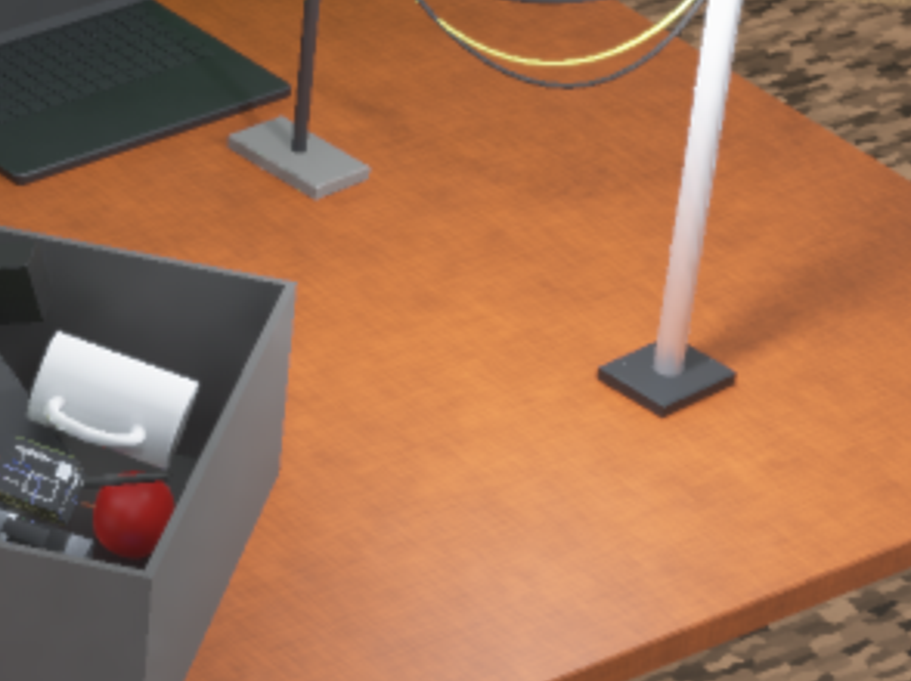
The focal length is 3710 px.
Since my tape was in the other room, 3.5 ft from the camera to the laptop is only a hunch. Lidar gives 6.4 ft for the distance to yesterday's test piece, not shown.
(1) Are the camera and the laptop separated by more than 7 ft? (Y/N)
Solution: Y
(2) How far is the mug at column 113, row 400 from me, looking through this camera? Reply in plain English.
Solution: The depth of the mug at column 113, row 400 is 8.7 ft.
